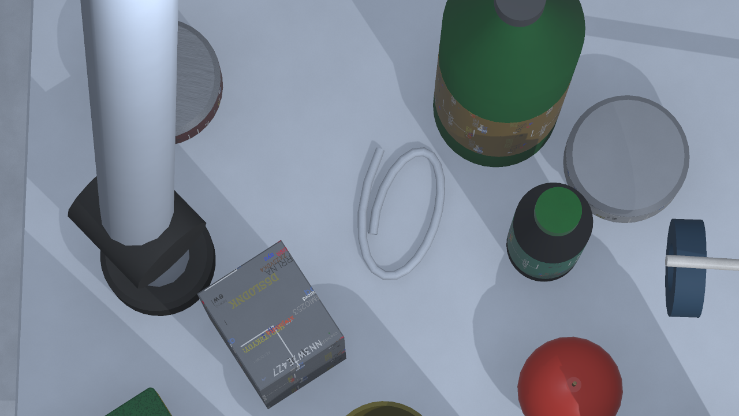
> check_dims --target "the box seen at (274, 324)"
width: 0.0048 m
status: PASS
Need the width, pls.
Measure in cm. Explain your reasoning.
0.0048 m can't be right, so I'll go by the picture.
Depth ≈ 163.5 cm
Endpoints: (231, 352), (317, 296)
Span in the image = √((317 − 231)² + (352 − 296)²) = 103 px
Focal length ≈ 2550 px
Real span = depth × span in the image ÷ focal length = 163.5 × 103 ÷ 2550 = 6.6 cm
